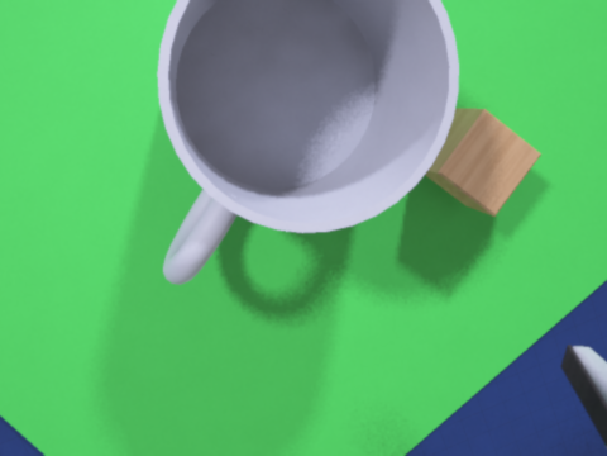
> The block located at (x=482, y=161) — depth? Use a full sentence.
Along the camera's viewing axis, the block located at (x=482, y=161) is 26.4cm out.
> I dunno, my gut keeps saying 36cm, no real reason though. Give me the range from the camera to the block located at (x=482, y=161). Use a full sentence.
The camera depth at the block located at (x=482, y=161) is 26.4cm.
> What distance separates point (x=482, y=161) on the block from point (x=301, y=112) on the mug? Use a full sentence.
In the real scene, point (x=482, y=161) on the block and point (x=301, y=112) on the mug are separated by 7.6cm, point to point.
